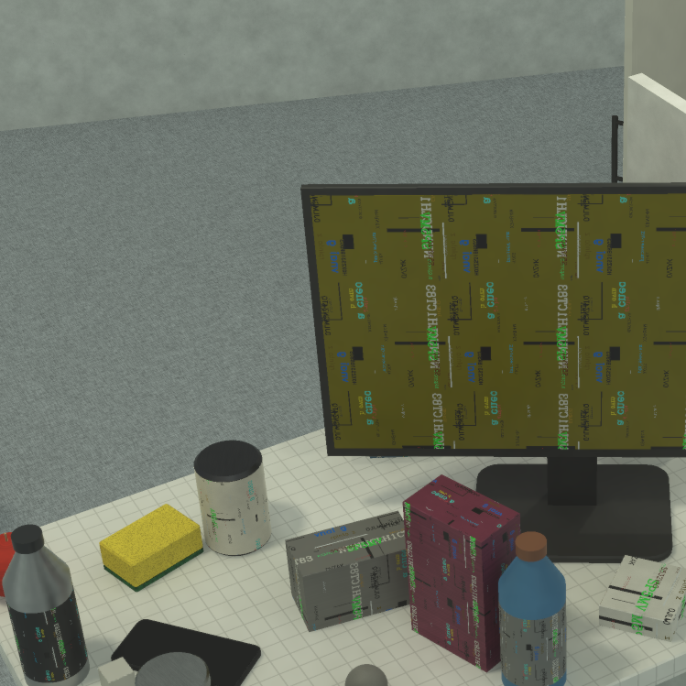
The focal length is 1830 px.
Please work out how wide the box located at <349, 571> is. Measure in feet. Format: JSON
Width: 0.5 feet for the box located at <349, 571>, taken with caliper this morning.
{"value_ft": 0.5}

